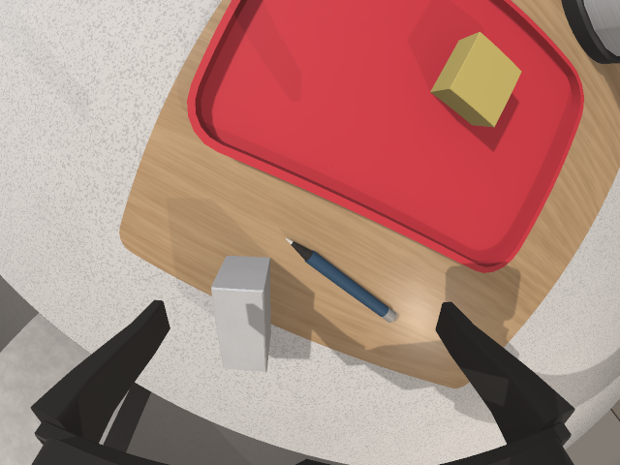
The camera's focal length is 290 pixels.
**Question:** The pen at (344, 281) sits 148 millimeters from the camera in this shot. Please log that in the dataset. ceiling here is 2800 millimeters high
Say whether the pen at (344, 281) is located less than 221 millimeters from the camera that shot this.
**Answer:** yes

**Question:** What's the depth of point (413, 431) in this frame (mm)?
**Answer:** 222 millimeters

